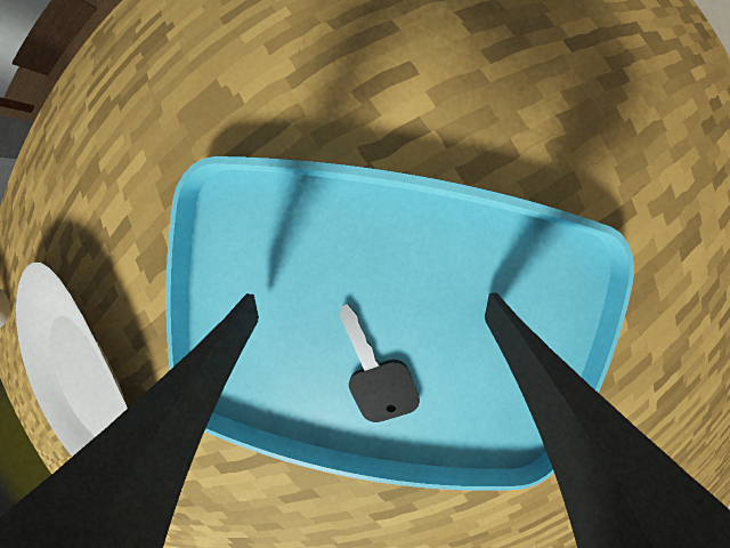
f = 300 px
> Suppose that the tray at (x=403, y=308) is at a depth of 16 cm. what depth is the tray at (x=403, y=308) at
16 cm
